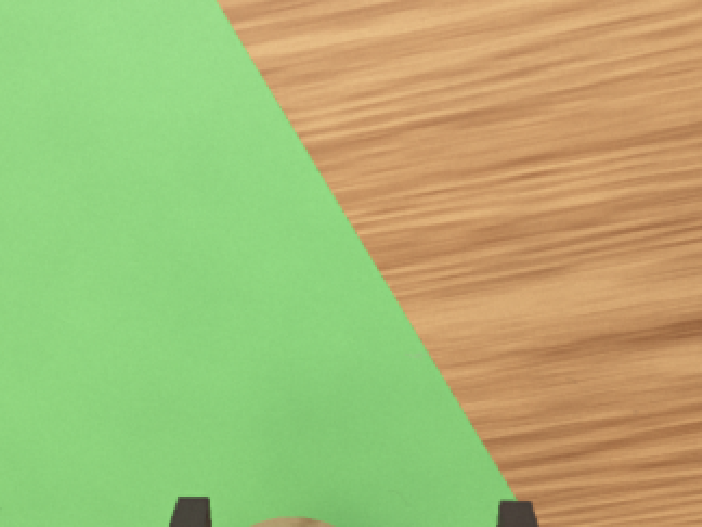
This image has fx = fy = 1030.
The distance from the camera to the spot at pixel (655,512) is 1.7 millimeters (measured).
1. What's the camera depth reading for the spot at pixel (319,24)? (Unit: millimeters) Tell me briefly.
126 millimeters from the camera.
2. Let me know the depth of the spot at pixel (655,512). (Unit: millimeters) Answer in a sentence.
It looks closer to 174 millimeters, so I'd double-check that 1.7 millimeters.
